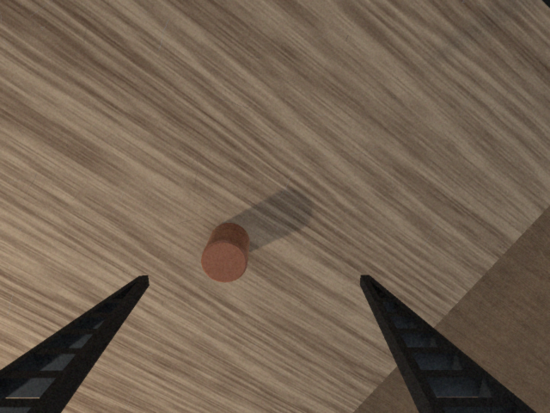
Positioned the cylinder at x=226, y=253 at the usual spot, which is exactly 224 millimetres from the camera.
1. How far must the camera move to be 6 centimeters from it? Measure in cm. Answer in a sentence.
It works out to 16.4 centimeters.
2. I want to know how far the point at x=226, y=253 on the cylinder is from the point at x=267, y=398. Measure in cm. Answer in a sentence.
I get 17.8 centimeters.
